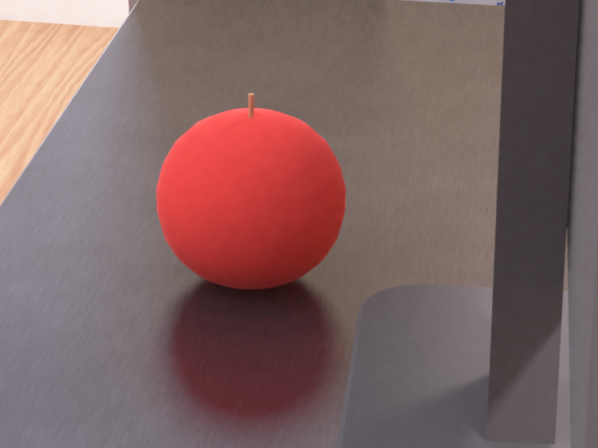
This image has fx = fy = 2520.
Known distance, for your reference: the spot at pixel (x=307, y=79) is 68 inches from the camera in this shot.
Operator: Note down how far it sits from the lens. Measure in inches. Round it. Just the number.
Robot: 68
